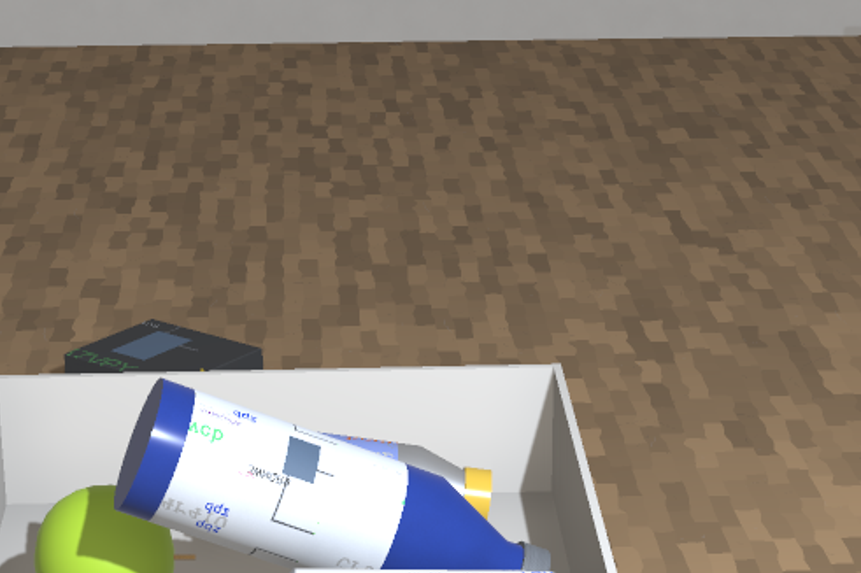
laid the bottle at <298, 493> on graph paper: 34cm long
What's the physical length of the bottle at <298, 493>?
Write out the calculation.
Real size ≈ 34.0 cm, as given
Answer: 34.0 cm
